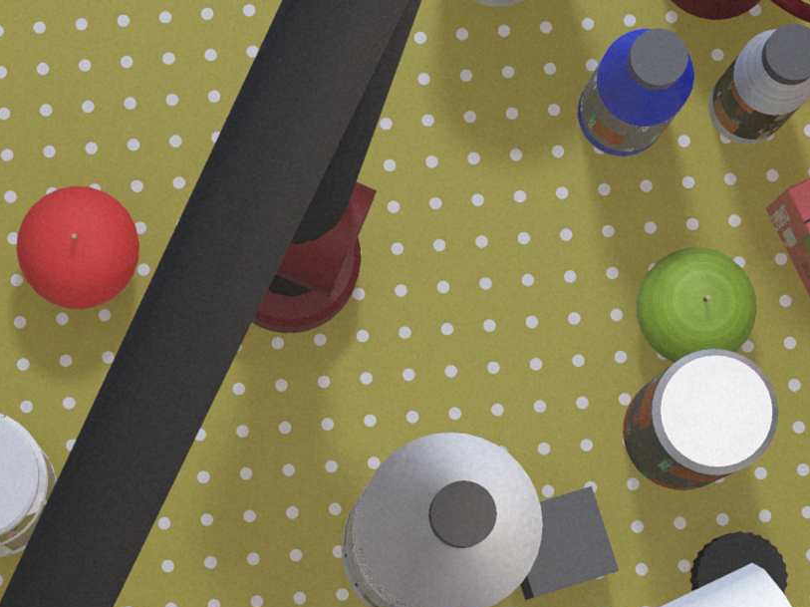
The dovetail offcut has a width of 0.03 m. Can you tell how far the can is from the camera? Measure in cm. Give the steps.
Physical size ≈ 6.4 cm
Edge pixels: (672, 365), (727, 475)
Size in the image = √((727 − 672)² + (475 − 365)²) = 123 px
Focal length ≈ 2890 px
Depth = focal length × physical size ÷ size in the image = 2890 × 6.4 ÷ 123 = 150.4 cm
